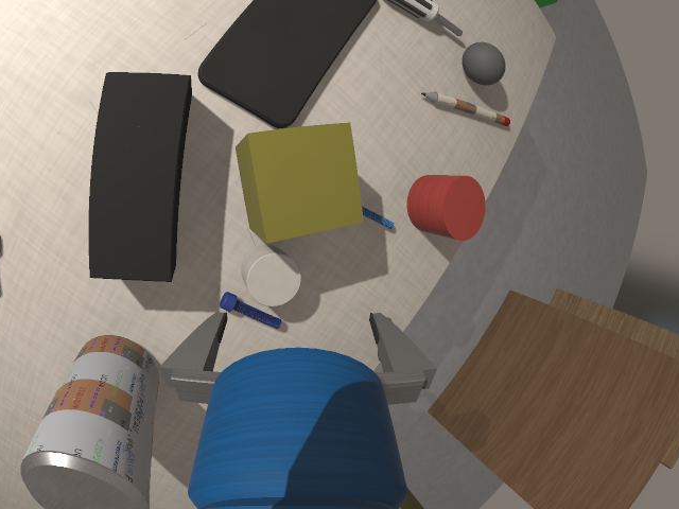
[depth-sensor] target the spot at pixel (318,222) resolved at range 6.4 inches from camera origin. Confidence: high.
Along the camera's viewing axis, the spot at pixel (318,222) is 6.4 inches out.
